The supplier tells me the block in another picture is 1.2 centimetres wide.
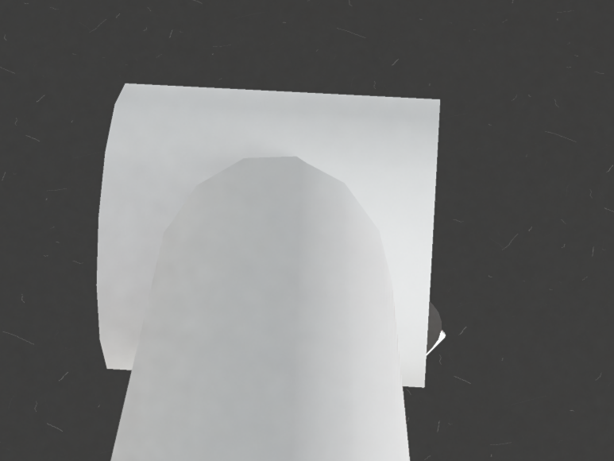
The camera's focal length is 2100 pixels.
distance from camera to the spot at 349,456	47.3 centimetres
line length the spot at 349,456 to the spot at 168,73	236.7 centimetres
